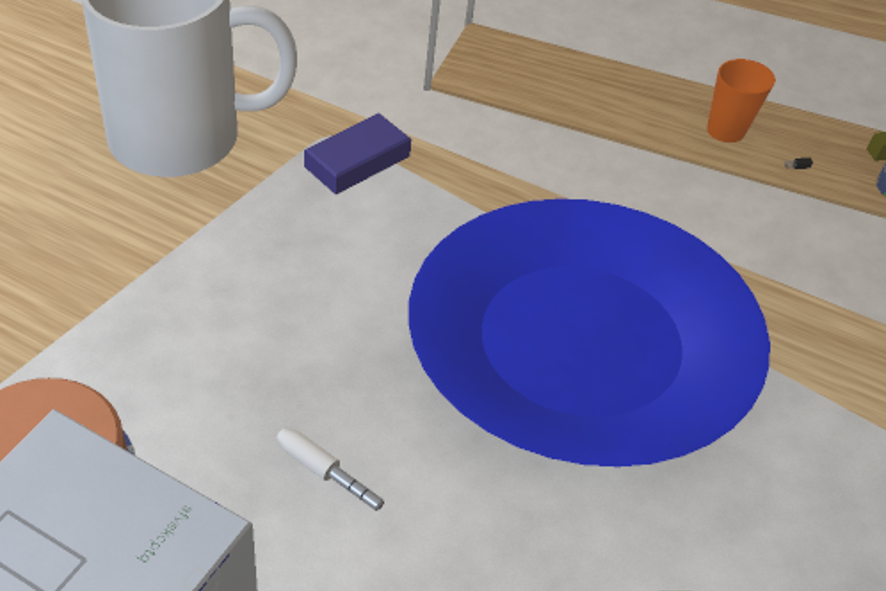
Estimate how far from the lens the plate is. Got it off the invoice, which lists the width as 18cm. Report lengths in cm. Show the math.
Real size ≈ 18.0 cm (given)
Opposite edges: (412, 288), (765, 377)
Size in pixels = √((765 − 412)² + (377 − 288)²) = 364 px
Focal length ≈ 1120 px
Depth = focal length × real size / size in pixels = 1120 × 18.0 / 364 = 55.4 cm
